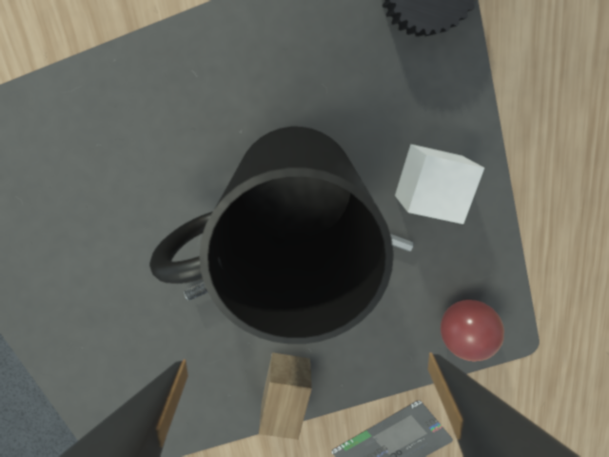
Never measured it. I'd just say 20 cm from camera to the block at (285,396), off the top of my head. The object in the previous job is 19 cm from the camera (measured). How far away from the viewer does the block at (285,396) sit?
Its depth is about 28.6 cm.
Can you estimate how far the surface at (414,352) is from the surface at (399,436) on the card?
approx 8.1 cm
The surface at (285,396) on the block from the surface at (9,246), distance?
That's roughly 20.6 cm.
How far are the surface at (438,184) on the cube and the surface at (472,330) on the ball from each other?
About 9.9 cm.
